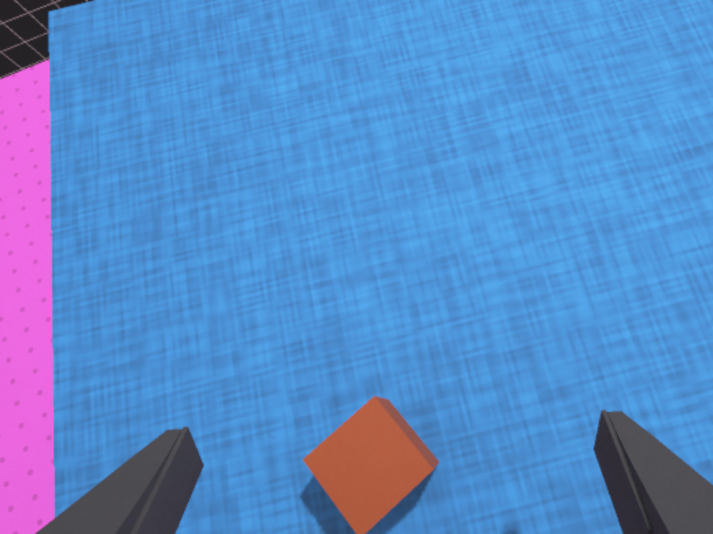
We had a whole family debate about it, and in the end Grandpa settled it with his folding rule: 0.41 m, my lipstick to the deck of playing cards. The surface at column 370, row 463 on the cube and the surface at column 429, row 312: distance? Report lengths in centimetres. 6.8 cm.
